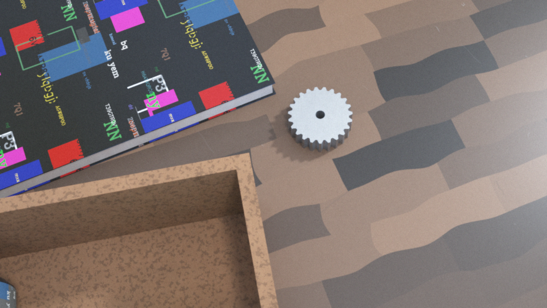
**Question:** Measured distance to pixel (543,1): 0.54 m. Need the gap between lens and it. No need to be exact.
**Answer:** 0.54 m.

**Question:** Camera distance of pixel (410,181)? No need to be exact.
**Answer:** 0.48 m.

